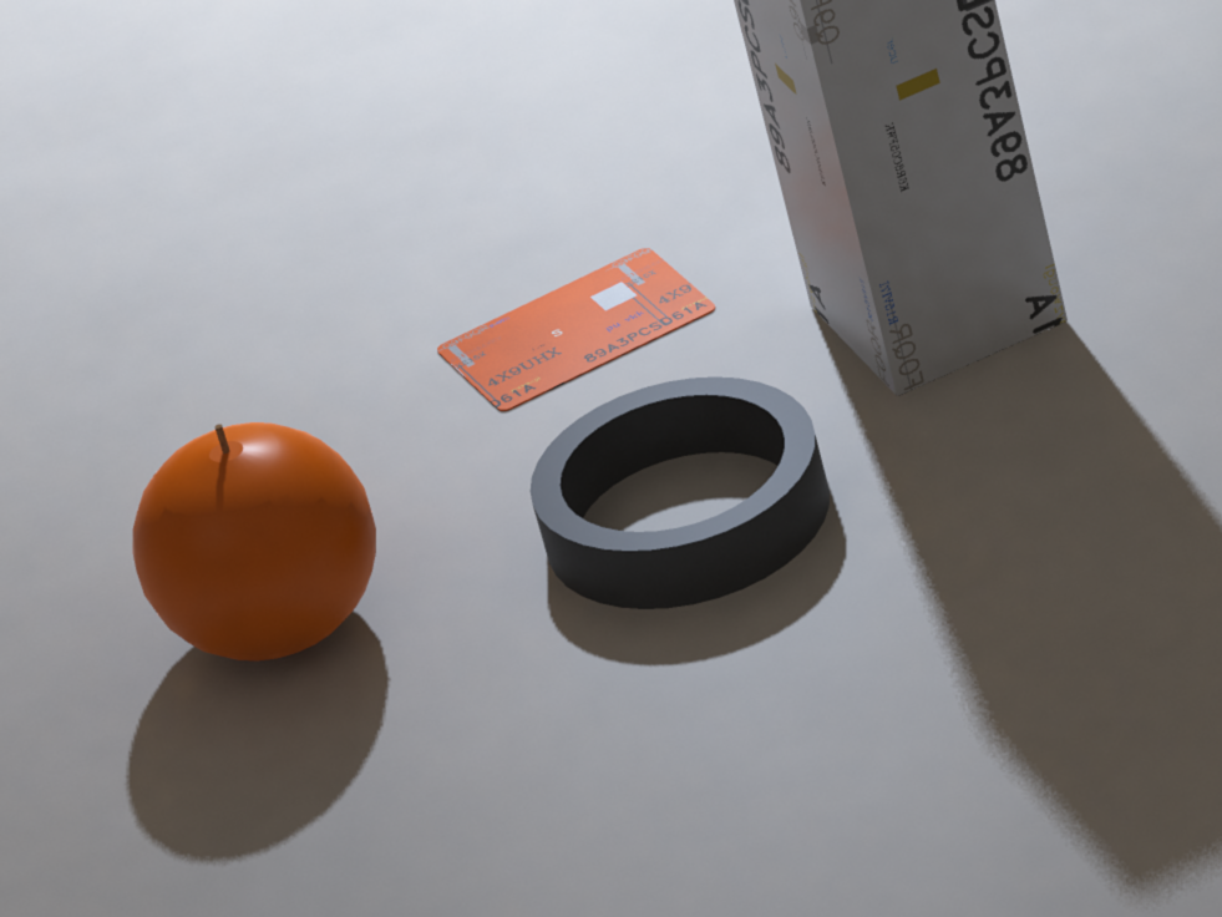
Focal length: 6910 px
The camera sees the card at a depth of 2.4m.
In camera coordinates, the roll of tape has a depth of 2.24m.
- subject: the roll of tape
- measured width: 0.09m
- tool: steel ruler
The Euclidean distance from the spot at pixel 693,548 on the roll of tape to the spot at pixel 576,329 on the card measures 0.17m.
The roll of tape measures 0.09m across.
